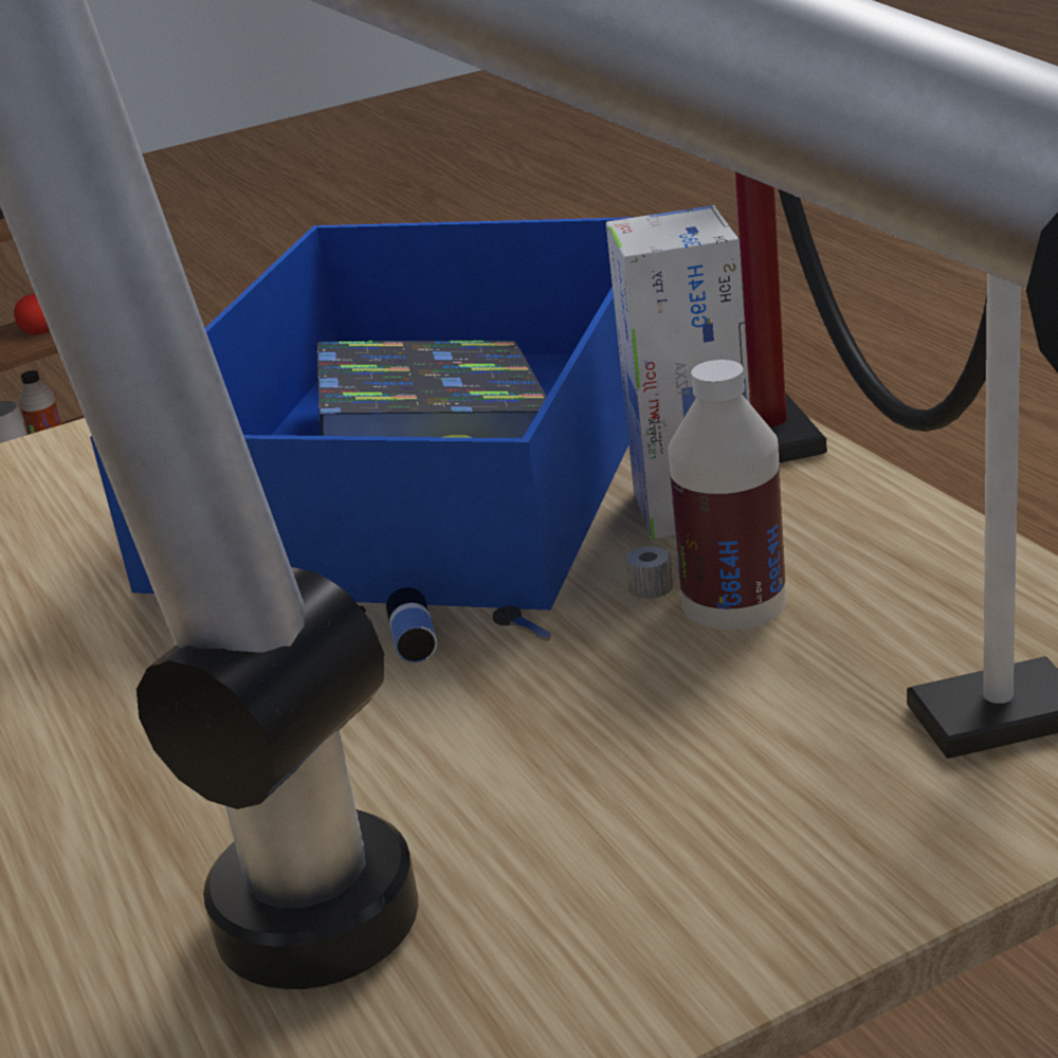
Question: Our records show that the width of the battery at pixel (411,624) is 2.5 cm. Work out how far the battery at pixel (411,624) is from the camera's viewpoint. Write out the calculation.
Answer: True size = 2.5 cm (given)
Edge pixels: (391, 629), (430, 620)
Size in the image = sqrt((430 - 391)**2 + (629 - 620)**2) = 40 px
Focal length ~ 1710 px
Depth = focal length * true size / size in the image = 1710 * 2.5 / 40 = 106.9 cm
